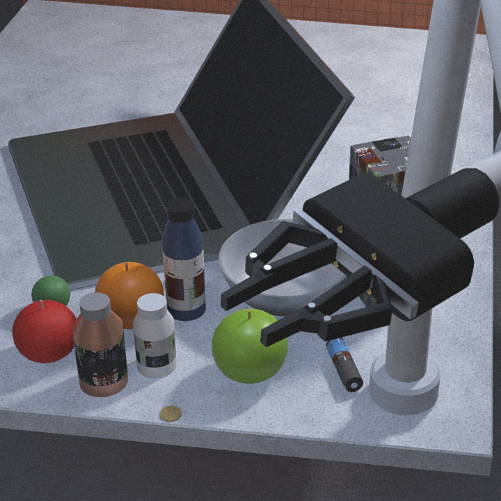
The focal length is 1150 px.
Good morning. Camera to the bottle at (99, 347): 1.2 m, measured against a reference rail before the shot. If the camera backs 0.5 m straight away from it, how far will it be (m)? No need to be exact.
1.7
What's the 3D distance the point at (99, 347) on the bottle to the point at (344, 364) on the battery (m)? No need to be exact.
0.26
